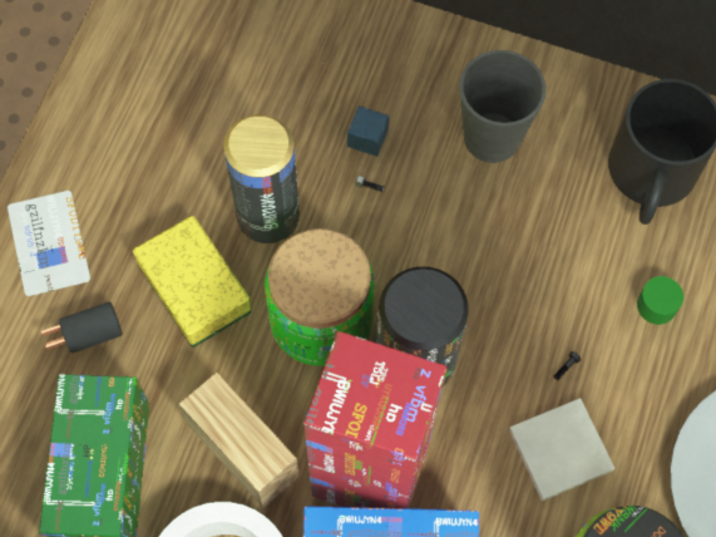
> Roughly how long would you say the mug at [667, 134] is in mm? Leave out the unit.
108
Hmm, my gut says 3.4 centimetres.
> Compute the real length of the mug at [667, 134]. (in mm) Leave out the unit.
108
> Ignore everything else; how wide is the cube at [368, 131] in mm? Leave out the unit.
31
